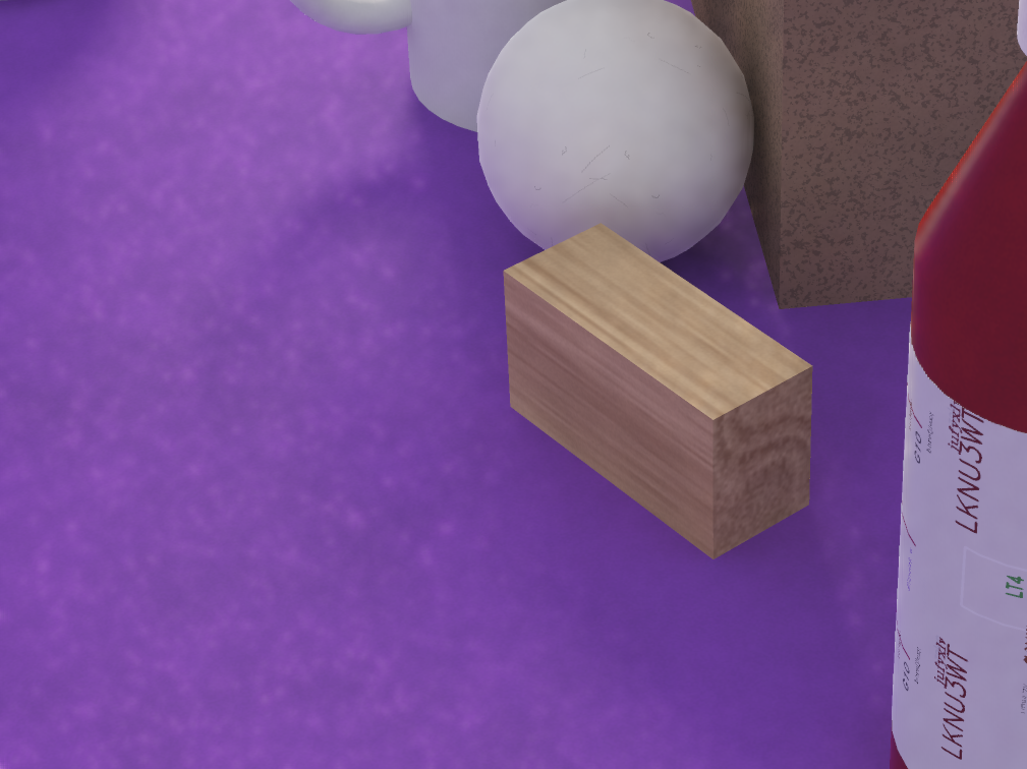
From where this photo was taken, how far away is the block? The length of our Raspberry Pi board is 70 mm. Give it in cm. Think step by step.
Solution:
Actual size ≈ 8.4 cm
Opposite edges: (506, 269), (809, 497)
Size in pixels = √((809 - 506)² + (497 - 269)²) = 379 px
Focal length ≈ 3070 px
Distance = focal length × actual size / size in pixels = 3070 × 8.4 / 379 = 68.0 cm
